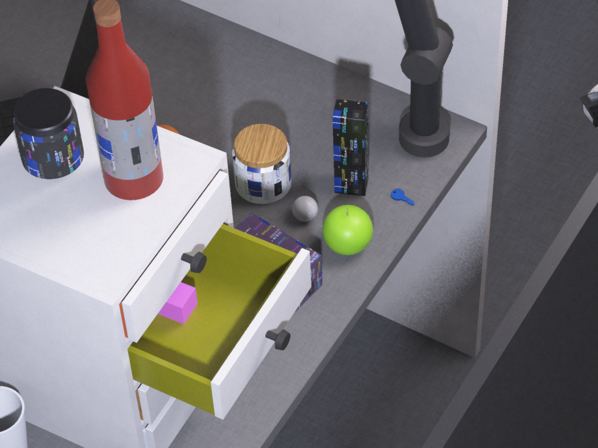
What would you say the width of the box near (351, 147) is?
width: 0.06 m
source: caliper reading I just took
0.06 m
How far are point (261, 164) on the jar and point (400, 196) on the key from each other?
Approximately 0.26 m
